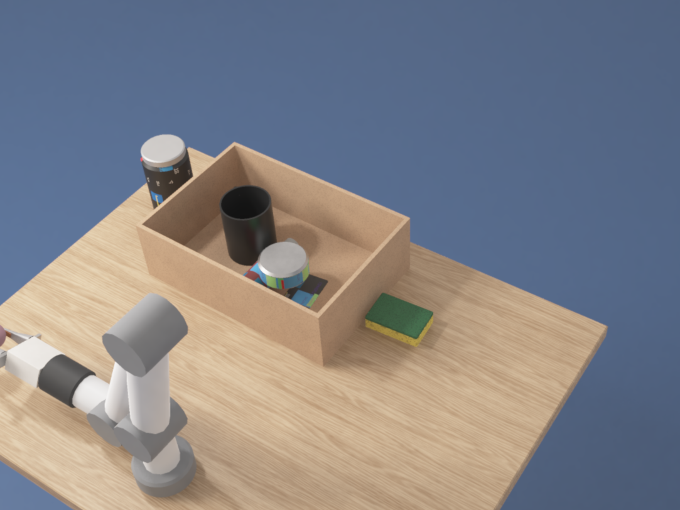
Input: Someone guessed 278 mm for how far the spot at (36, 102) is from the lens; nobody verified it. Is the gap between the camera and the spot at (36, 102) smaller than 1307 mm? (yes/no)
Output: No.
